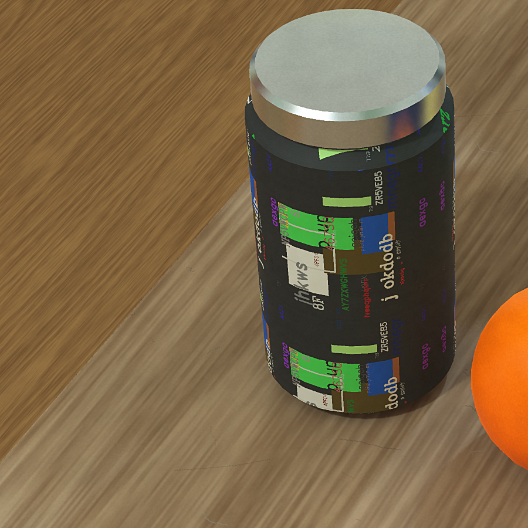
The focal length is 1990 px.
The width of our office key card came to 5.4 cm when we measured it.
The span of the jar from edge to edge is 7 cm.
